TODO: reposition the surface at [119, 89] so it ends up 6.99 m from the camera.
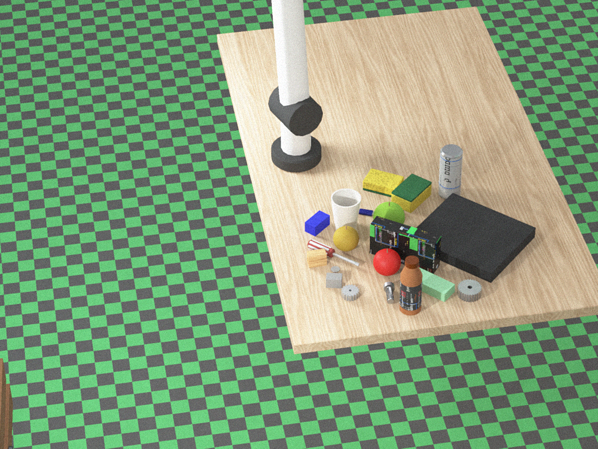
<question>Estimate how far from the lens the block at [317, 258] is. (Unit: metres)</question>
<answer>4.02</answer>
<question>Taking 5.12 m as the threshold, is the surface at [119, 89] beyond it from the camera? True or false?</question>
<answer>True.</answer>
